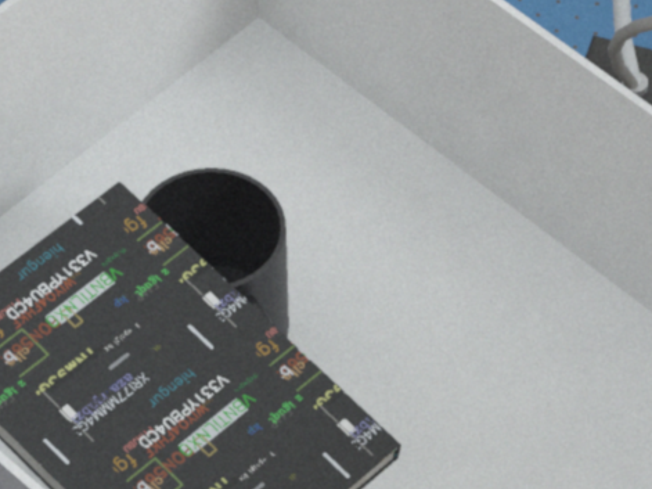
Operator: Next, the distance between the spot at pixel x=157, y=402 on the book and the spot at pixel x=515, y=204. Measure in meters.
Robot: The segment joining the spot at pixel x=157, y=402 on the book and the spot at pixel x=515, y=204 has a length of 0.31 meters.
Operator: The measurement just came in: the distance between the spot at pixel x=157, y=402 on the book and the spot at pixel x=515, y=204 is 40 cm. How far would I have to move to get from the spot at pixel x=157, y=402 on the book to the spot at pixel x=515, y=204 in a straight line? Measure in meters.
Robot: The distance from the spot at pixel x=157, y=402 on the book to the spot at pixel x=515, y=204 is 0.4 meters.
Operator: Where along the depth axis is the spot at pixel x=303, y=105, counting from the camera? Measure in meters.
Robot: The distance from the camera to the spot at pixel x=303, y=105 is 2.47 meters.
